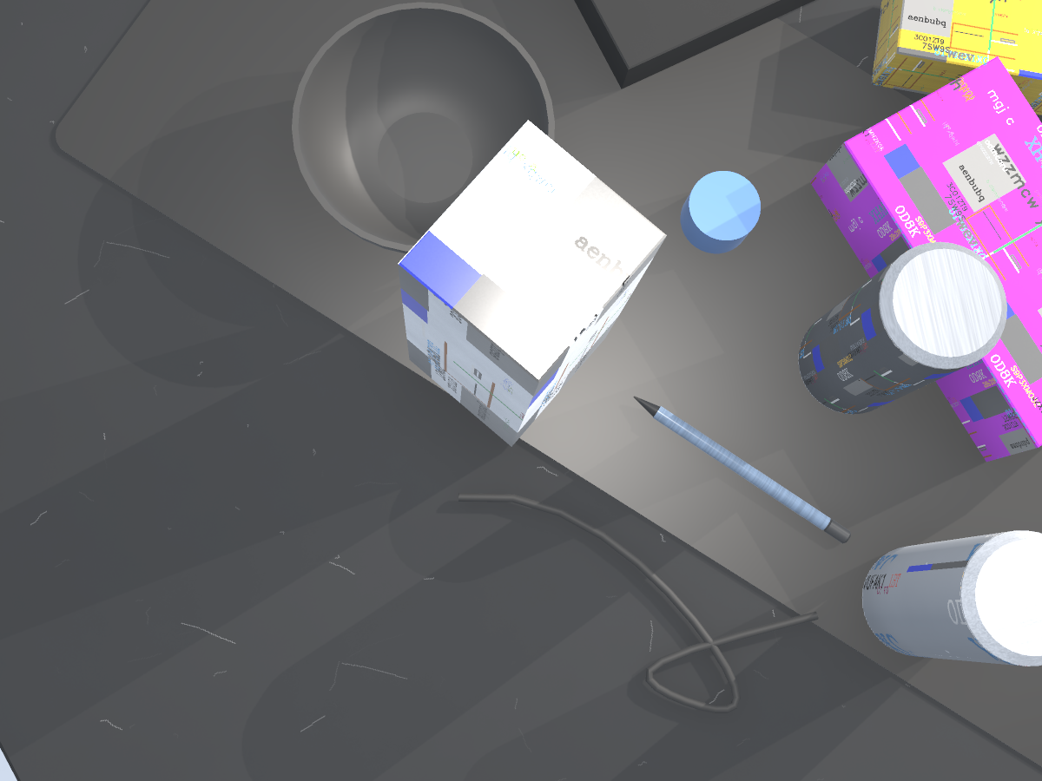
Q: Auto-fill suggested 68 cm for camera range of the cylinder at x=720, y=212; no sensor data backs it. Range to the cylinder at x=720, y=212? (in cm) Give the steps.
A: Actual size ~ 3.5 cm
Opposite edges: (692, 190), (747, 234)
Size in pixels = sqrt((747 - 692)**2 + (234 - 190)**2) = 70 px
Focal length ~ 1340 px
Depth = focal length * actual size / size in pixels = 1340 * 3.5 / 70 = 67.0 cm
